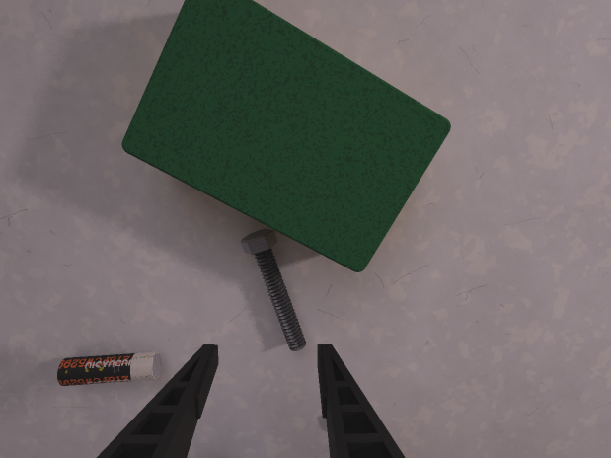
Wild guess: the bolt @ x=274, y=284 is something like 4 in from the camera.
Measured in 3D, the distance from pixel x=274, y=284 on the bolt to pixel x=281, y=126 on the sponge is 3.2 in.
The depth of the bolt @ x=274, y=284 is 7.7 in.
